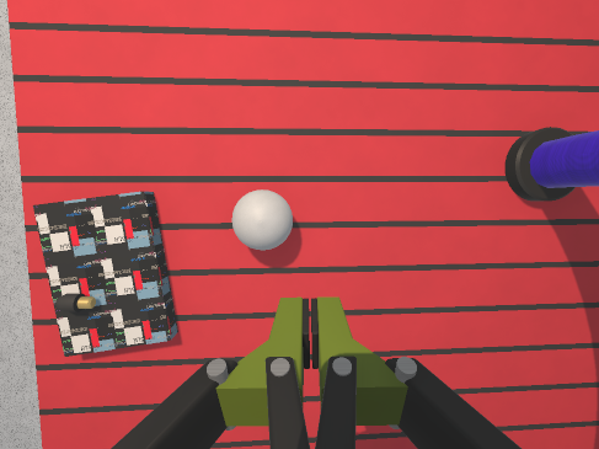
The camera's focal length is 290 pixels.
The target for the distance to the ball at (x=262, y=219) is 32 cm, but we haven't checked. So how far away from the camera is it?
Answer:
29 cm
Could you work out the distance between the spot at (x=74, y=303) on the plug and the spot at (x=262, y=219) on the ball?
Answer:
22 cm
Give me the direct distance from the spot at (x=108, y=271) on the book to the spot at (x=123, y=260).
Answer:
2 cm
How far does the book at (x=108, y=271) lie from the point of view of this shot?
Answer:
32 cm
